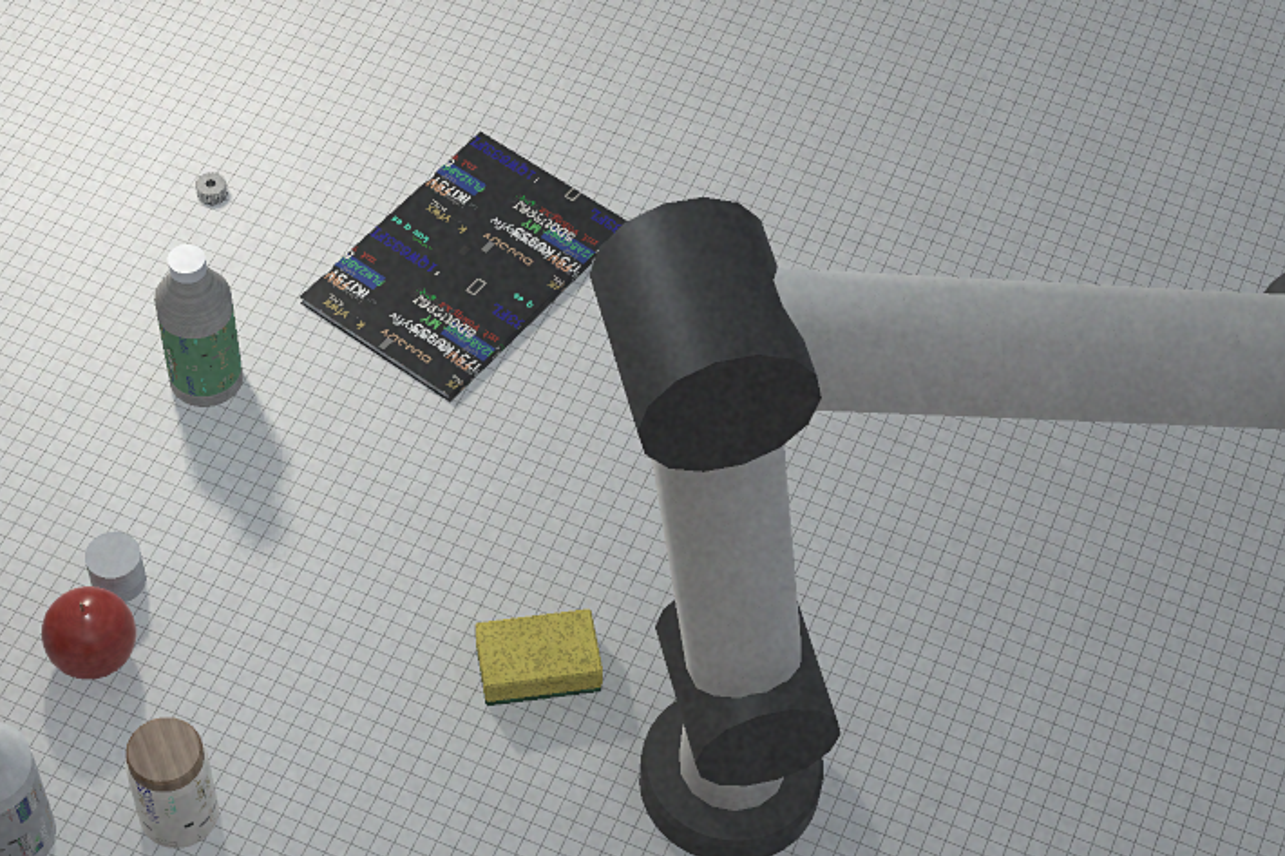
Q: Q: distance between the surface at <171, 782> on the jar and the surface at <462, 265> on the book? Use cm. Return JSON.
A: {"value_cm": 60}
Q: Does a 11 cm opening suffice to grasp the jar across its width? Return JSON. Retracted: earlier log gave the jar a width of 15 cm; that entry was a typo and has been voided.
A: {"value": true}
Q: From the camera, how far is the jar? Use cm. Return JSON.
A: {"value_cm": 177}
